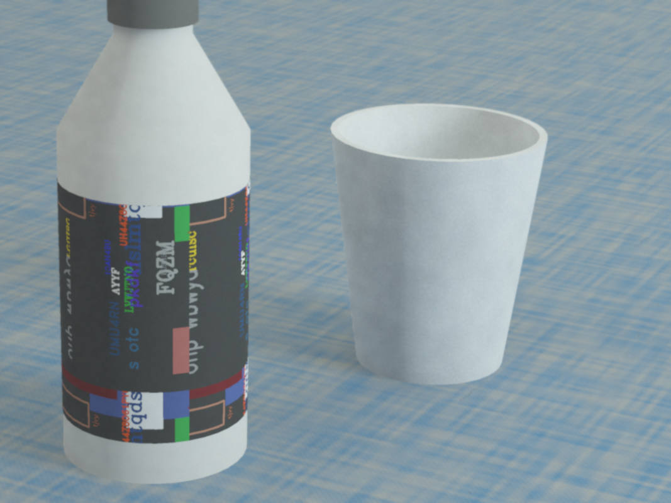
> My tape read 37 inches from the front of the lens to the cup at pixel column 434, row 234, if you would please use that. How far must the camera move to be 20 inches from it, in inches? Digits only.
17
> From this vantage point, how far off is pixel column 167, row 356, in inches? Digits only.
33.1
